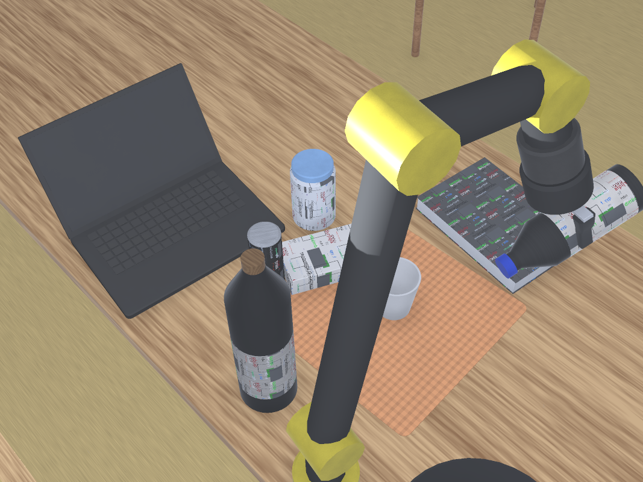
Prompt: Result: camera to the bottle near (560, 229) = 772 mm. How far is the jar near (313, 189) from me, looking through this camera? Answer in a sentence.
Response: Along the camera's viewing axis, the jar near (313, 189) is 1021 mm out.

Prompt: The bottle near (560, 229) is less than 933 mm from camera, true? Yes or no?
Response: Yes

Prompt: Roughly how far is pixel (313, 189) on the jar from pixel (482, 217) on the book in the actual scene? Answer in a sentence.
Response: A straight line from pixel (313, 189) on the jar to pixel (482, 217) on the book would be 221 mm long.

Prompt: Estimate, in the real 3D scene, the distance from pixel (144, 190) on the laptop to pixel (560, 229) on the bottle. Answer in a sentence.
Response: Pixel (144, 190) on the laptop and pixel (560, 229) on the bottle are 569 mm apart.

